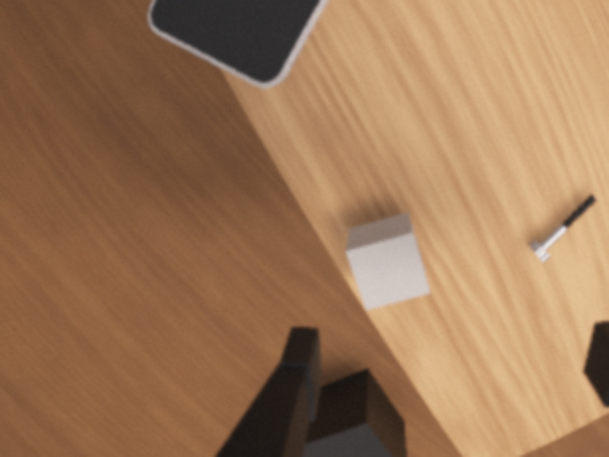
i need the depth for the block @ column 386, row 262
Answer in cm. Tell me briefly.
About 18.8 centimetres from the camera.

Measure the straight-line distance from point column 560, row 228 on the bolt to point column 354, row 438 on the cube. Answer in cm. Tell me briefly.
13.5 centimetres or so.

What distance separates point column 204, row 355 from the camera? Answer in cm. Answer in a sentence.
Point column 204, row 355 sits about 25.3 centimetres away.

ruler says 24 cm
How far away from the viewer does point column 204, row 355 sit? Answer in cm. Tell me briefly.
Using the given value, 24 centimetres.

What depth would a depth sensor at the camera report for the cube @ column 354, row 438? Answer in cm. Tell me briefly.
Depth: 19.3 centimetres.

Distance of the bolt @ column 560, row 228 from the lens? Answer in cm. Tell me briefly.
18.2 centimetres from the camera.

